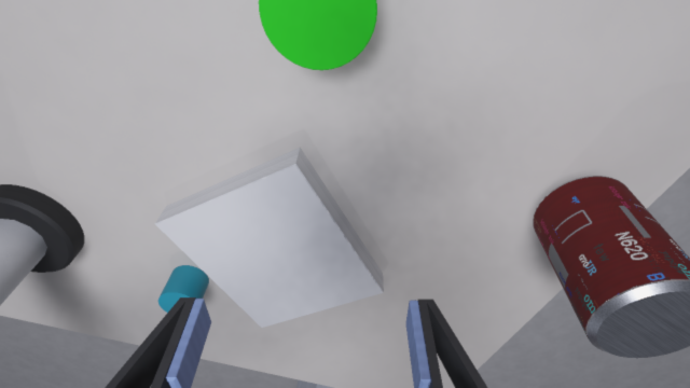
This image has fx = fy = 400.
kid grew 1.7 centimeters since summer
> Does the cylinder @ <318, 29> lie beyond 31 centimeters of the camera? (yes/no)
No
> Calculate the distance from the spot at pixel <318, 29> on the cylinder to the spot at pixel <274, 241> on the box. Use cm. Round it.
18 centimeters
